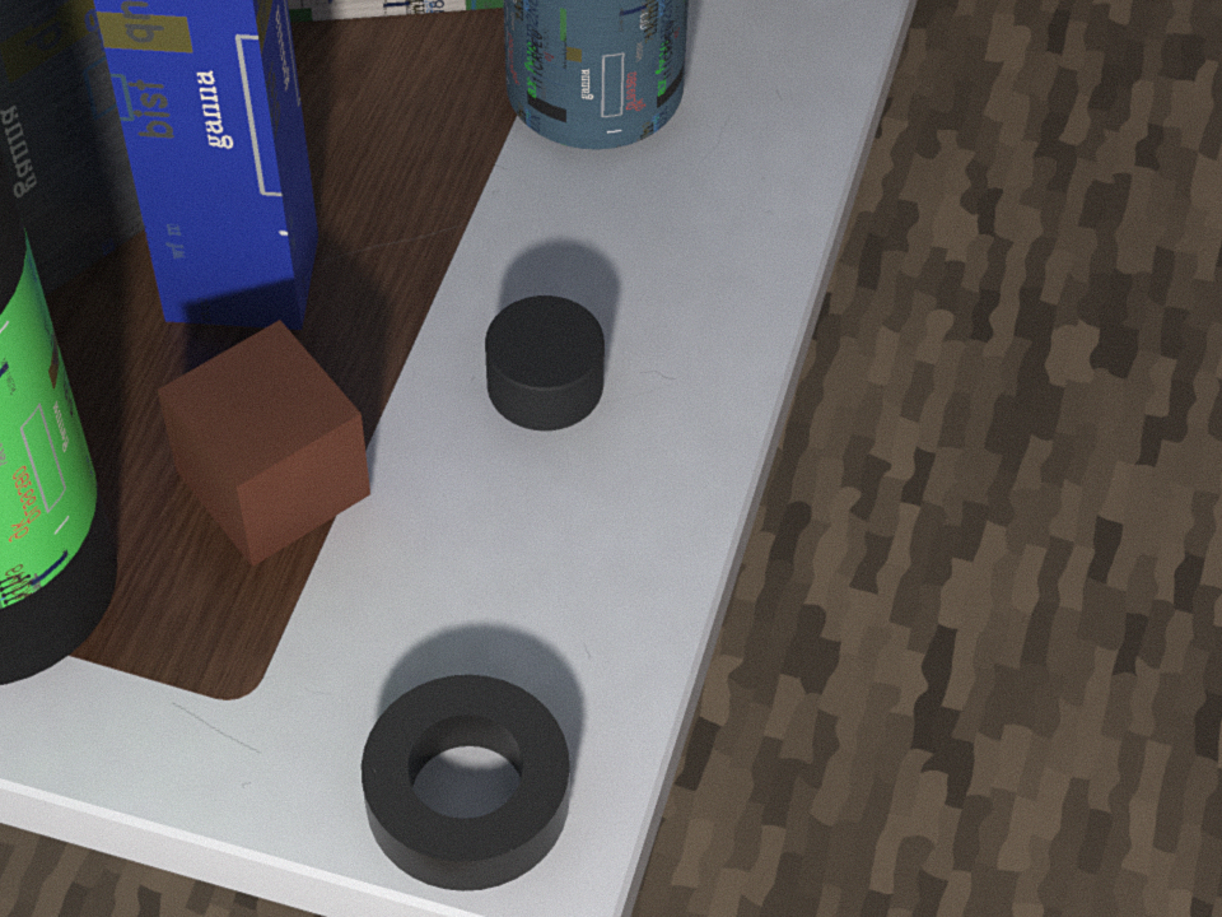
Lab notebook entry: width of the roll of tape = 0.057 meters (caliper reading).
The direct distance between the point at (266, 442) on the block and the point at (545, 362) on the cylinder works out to 0.094 meters.
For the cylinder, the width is 0.036 meters.
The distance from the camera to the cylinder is 0.751 meters.
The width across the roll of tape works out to 0.057 meters.
